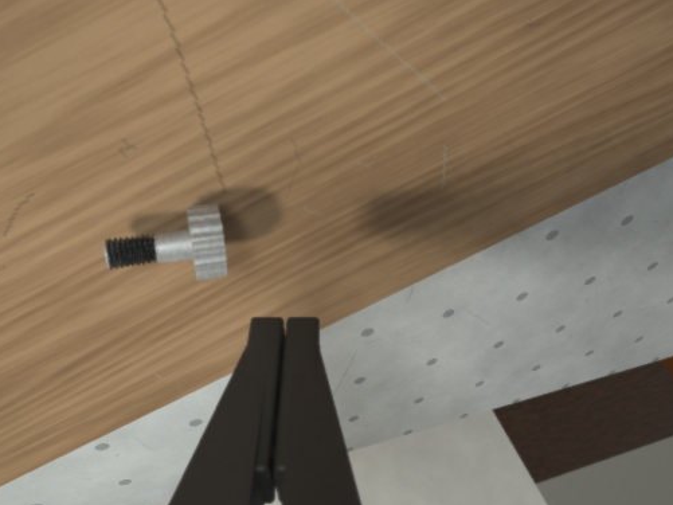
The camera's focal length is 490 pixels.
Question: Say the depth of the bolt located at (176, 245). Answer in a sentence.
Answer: The bolt located at (176, 245) sits about 12.1 centimeters away.

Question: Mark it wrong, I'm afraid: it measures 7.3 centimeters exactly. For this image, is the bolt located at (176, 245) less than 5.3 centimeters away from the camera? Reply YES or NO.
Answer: NO

